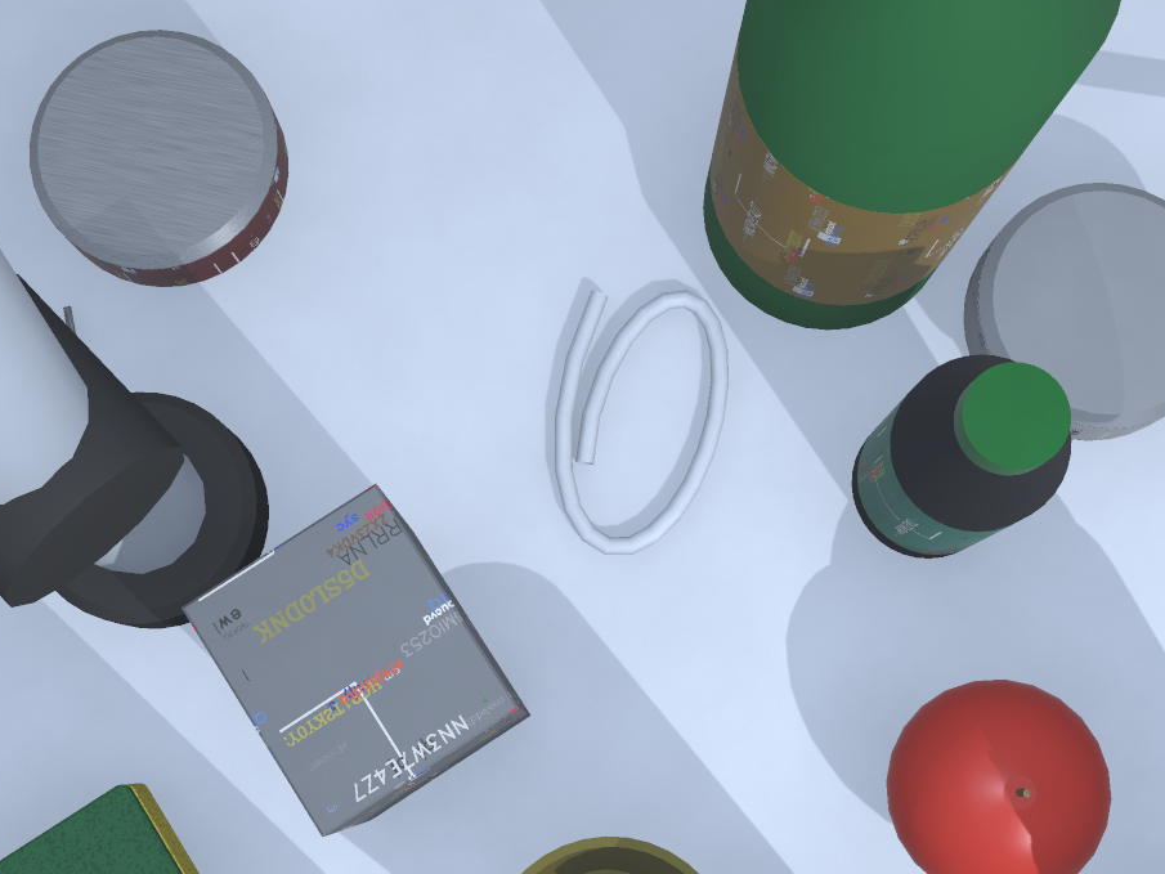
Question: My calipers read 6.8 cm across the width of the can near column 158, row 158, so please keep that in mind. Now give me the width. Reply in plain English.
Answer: 6.8 cm wide.

